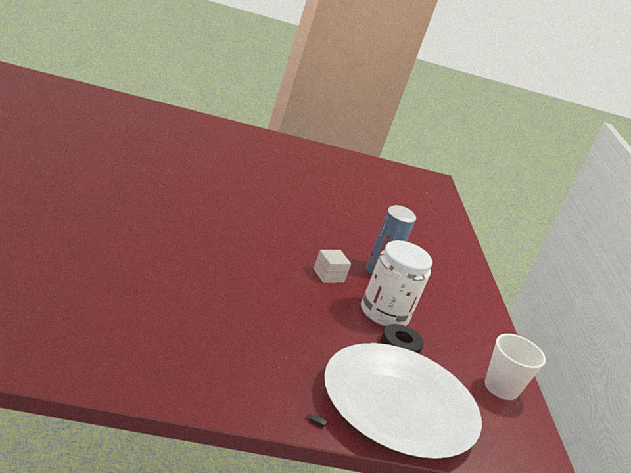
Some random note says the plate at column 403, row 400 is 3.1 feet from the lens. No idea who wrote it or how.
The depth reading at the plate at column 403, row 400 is 4.5 feet.
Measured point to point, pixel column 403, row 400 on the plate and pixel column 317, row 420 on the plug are 0.5 feet apart.
